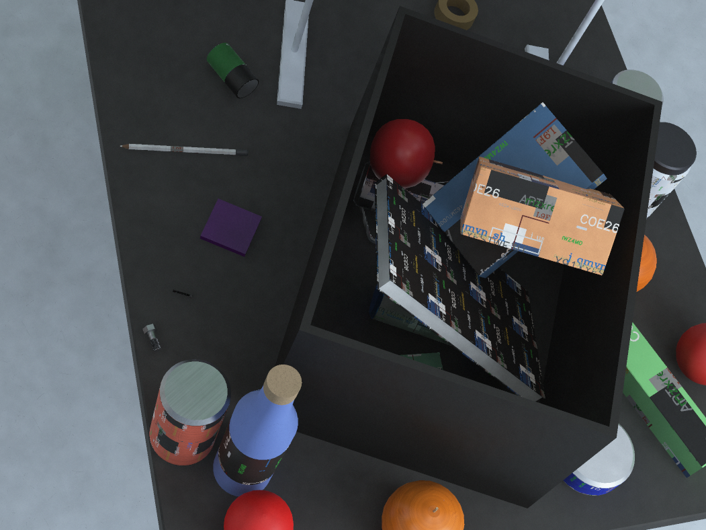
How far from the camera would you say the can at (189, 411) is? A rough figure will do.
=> Approx. 1.06 metres.
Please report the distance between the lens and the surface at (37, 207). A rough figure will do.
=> Approx. 2.01 metres.
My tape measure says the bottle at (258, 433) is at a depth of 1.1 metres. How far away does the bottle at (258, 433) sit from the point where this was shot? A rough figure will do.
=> 1.1 metres.
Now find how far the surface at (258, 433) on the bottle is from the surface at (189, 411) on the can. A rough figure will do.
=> Approx. 0.08 metres.
